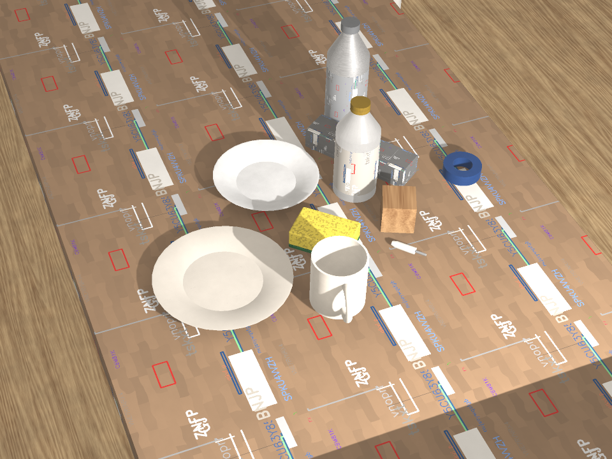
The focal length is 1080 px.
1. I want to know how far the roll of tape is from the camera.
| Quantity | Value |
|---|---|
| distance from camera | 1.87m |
1.87m
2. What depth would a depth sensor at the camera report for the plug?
1.76m
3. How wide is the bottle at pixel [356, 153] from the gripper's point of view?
0.07m
